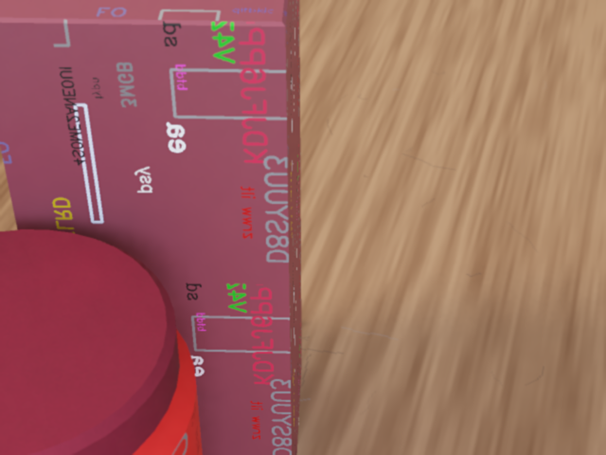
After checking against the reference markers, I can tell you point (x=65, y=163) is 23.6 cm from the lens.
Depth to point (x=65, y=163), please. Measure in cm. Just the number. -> 23.6
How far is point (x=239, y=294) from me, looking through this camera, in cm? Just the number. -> 25.7
